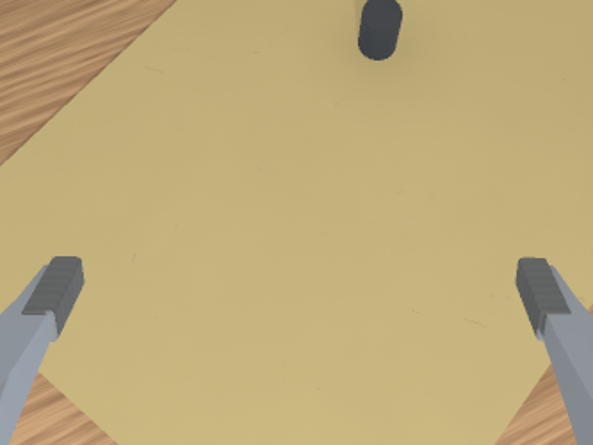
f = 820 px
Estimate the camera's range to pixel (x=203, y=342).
38.7 cm.

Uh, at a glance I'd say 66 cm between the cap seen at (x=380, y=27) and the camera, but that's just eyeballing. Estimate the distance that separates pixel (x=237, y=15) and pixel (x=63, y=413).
21.8 cm.

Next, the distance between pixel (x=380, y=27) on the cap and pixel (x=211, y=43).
9.3 cm.

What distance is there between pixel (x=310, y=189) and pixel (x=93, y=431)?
14.9 cm.

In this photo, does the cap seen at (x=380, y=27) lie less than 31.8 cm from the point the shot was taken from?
No.

